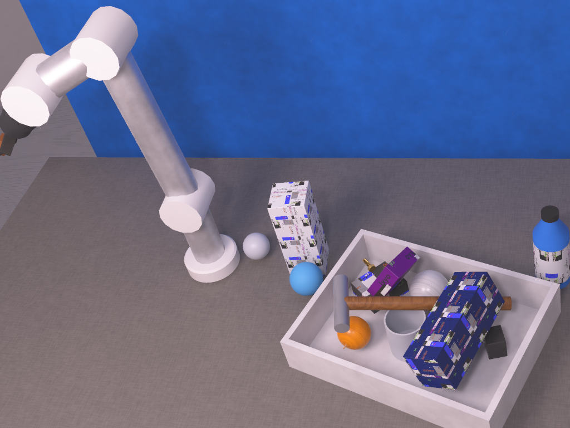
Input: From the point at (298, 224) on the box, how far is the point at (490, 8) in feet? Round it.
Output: Straight line: 2 ft.
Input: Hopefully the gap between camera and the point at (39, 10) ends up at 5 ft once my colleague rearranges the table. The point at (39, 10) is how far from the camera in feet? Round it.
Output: 7 ft or so.
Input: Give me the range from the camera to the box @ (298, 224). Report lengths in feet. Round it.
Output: It's about 6 ft away.
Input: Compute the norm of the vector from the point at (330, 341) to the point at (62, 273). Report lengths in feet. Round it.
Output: I get 2 ft.
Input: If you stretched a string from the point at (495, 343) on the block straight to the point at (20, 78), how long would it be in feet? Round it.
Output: My estimate is 3 ft.
